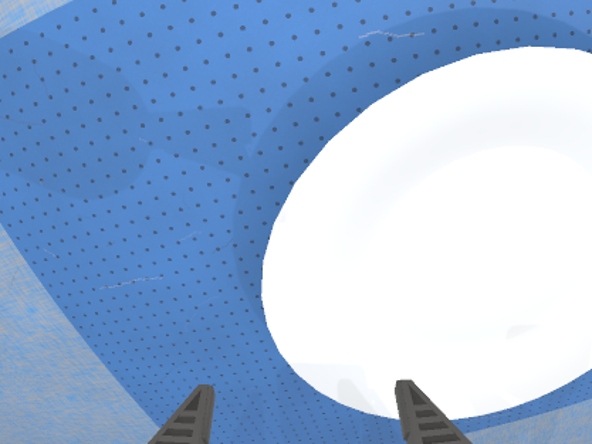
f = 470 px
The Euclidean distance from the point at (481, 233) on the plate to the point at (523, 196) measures 2.6 cm.
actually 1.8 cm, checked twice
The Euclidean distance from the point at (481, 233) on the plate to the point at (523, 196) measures 1.8 cm.
